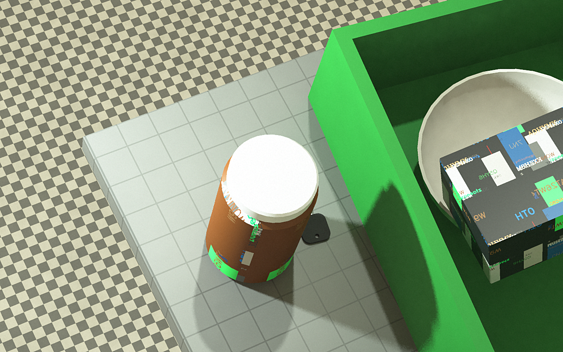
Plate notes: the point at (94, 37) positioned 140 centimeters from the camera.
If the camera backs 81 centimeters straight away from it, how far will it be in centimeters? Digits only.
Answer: 221
